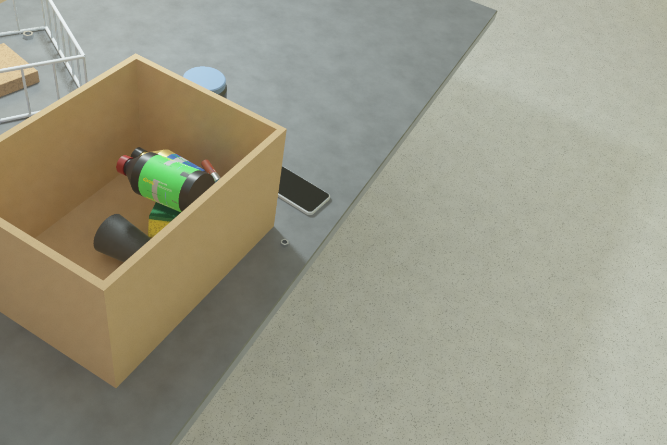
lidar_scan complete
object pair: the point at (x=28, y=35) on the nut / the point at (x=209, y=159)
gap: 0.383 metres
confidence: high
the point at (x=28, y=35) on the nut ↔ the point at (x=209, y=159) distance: 0.383 metres
